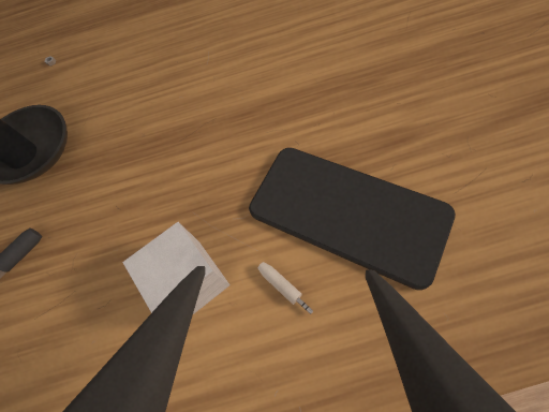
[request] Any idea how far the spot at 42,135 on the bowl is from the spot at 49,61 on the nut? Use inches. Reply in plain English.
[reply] Approximately 4.2 in.
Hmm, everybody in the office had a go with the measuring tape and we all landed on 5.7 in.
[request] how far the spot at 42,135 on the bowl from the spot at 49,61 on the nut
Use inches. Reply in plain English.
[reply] 5.7 in, going by the figure you gave.
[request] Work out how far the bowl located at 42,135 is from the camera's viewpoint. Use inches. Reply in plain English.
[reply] It's 18.4 in away.
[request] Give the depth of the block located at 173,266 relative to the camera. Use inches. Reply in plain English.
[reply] 12 in from the camera.
